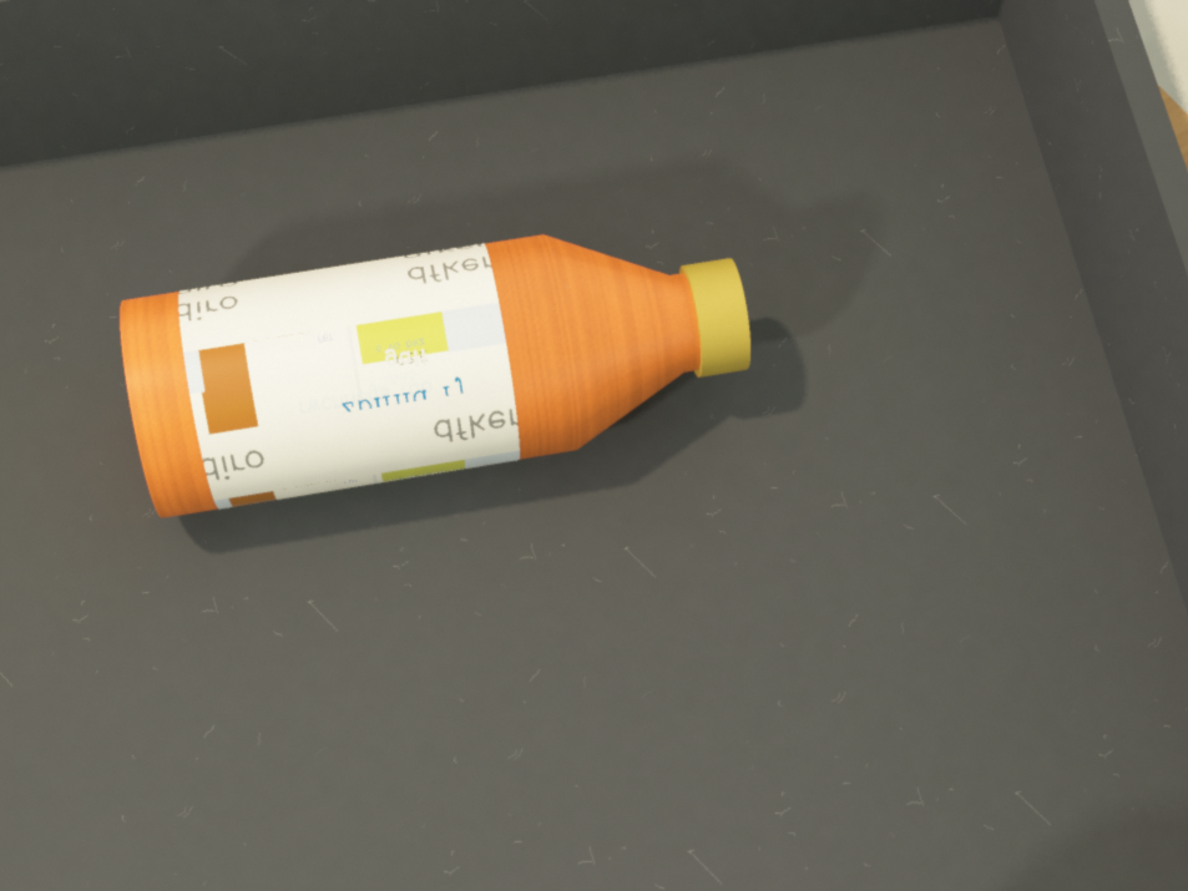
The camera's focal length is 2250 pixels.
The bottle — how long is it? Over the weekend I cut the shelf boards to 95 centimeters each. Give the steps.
Depth ~ 57.2 cm
Edge pixels: (131, 411), (746, 312)
Span in pixels = sqrt((746 - 131)**2 + (411 - 312)**2) = 623 px
Actual span = depth * span in pixels / focal length = 57.2 * 623 / 2250 = 15.8 cm
